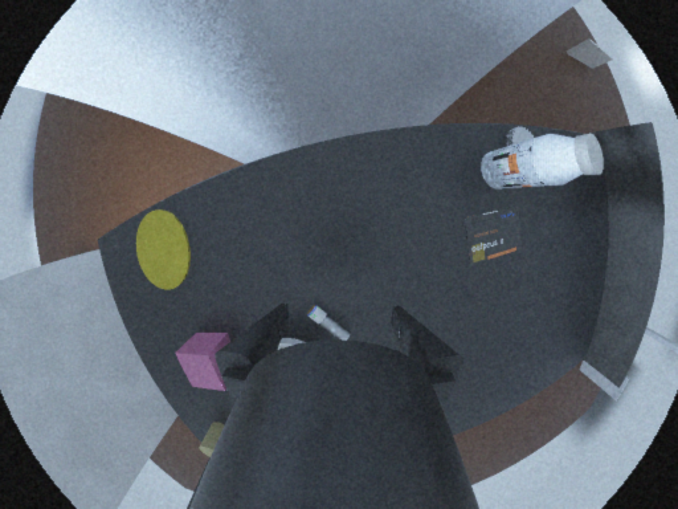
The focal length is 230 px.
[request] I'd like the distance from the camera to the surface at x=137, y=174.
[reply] about 1.053 m
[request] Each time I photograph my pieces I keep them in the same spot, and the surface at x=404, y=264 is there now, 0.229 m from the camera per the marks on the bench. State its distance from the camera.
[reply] 0.229 m
